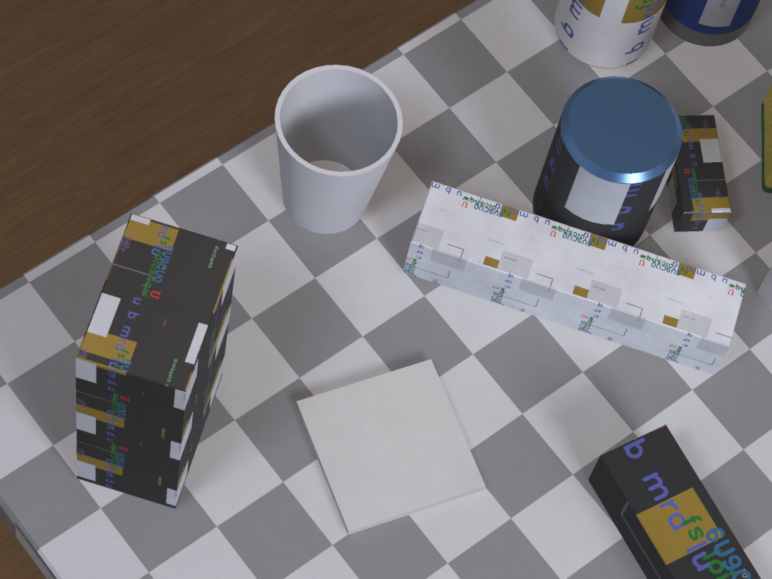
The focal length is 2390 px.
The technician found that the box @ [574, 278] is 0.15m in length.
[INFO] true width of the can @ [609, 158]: 0.05m.
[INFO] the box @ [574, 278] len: 0.15m.
